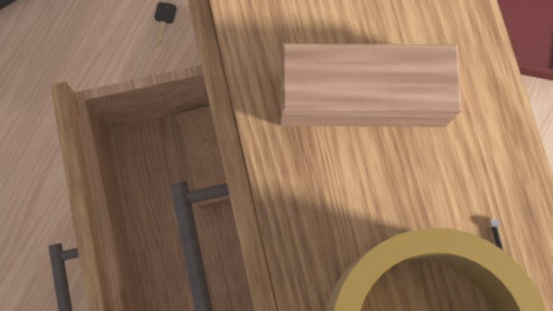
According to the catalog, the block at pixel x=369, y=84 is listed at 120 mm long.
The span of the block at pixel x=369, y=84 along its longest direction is 120 mm.
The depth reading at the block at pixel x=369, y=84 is 587 mm.
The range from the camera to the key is 1390 mm.
